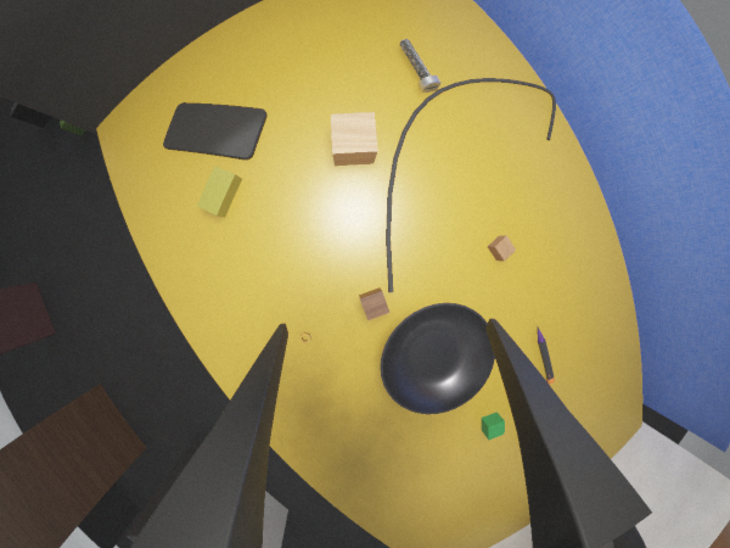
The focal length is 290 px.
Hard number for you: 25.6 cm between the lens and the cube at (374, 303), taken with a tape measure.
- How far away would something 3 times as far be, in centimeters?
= 76.8
